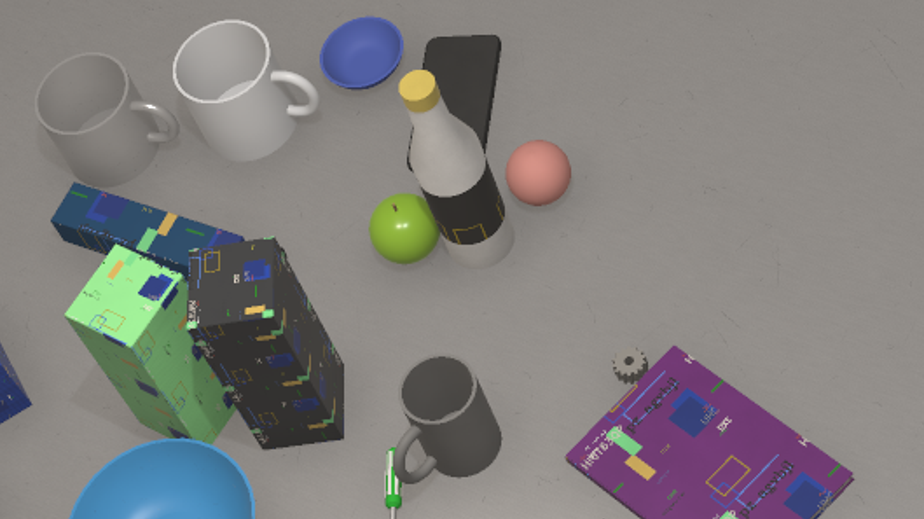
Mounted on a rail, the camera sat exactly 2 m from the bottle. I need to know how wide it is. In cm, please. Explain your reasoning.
Depth = 200.0 cm (given)
Edges: (419, 181), (484, 155)
Size in the image = √((484 - 419)² + (181 - 155)²) = 70 px
Focal length ≈ 2490 px
Real size = depth · size in the image / focal length = 200.0 · 70 / 2490 = 5.6 cm
